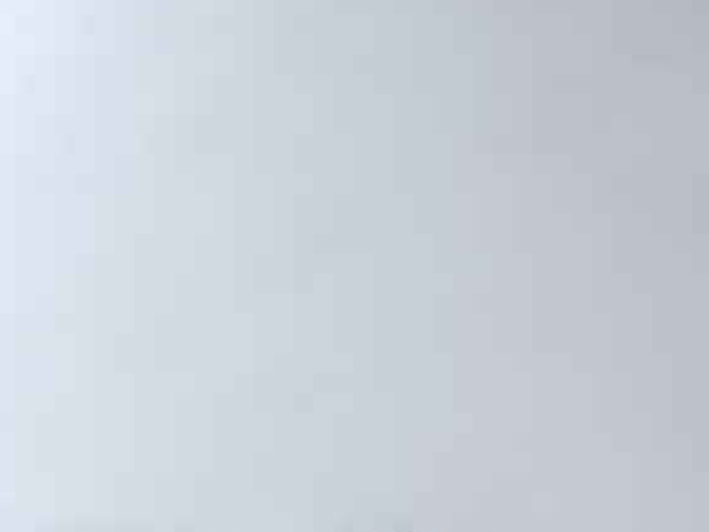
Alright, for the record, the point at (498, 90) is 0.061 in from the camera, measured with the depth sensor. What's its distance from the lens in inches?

0.061 in can't be right. It looks like about 13.2 in.

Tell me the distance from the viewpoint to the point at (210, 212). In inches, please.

12.7 in

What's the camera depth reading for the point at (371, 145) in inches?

13 in

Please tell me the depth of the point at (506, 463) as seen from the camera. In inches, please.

9.2 in

